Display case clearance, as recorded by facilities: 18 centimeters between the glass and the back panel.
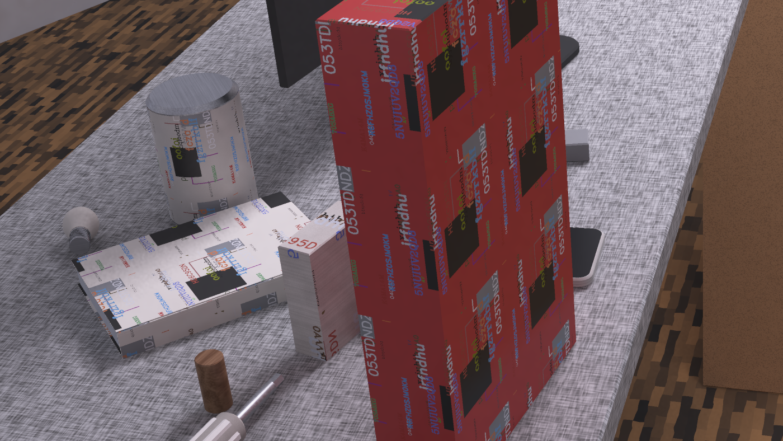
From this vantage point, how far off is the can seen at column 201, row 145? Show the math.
Physical size ≈ 11.4 cm
Opposite edges: (187, 74), (217, 211)
Size in the image = √((217 - 187)² + (211 - 74)²) = 140 px
Focal length ≈ 1380 px
Depth = focal length · physical size / size in the image = 1380 · 11.4 / 140 = 112.4 cm
